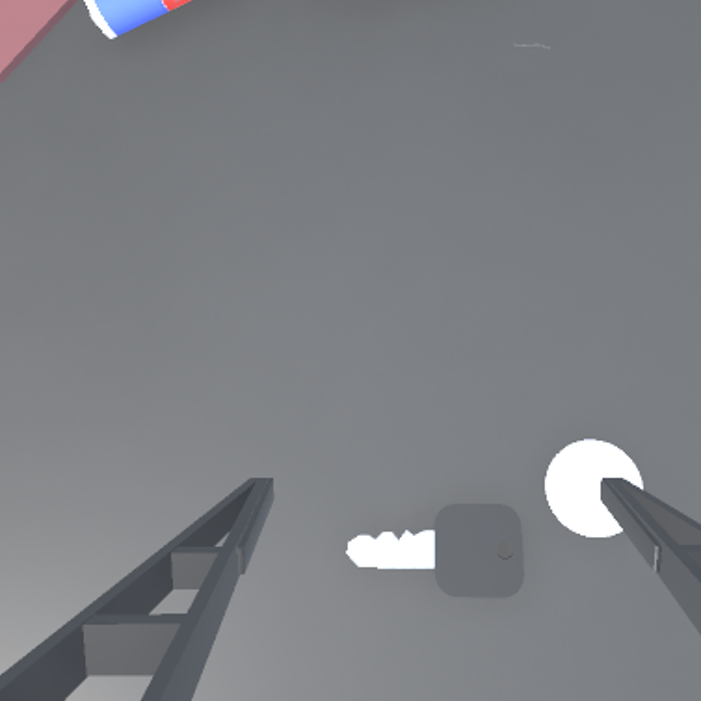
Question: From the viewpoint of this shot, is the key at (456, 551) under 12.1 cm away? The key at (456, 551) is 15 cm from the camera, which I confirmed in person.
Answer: no

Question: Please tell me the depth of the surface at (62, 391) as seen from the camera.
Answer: around 18.6 cm

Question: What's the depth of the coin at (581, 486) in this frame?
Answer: around 14.9 cm

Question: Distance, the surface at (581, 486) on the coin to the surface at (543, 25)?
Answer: around 13.6 cm

